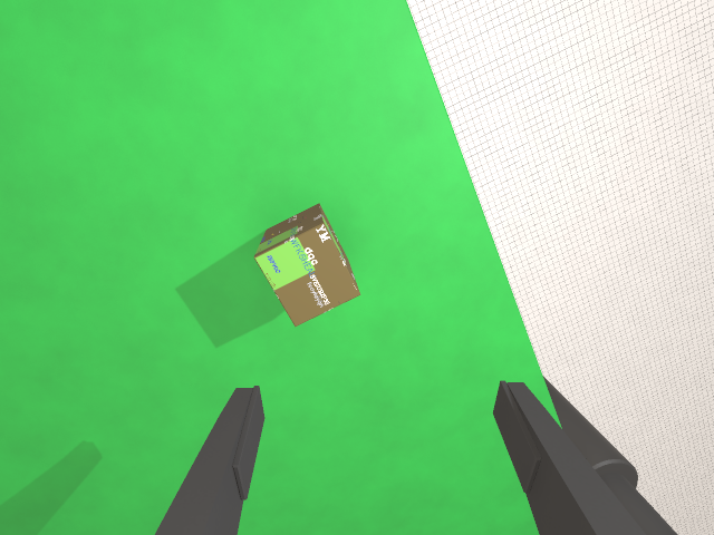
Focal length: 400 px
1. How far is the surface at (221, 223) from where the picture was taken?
38.2 cm
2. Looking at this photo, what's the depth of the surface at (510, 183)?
132.9 cm
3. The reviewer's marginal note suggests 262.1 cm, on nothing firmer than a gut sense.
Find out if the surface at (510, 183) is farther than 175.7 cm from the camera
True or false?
false
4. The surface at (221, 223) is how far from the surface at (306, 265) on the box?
12.8 cm
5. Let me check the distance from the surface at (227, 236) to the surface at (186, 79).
13.9 cm
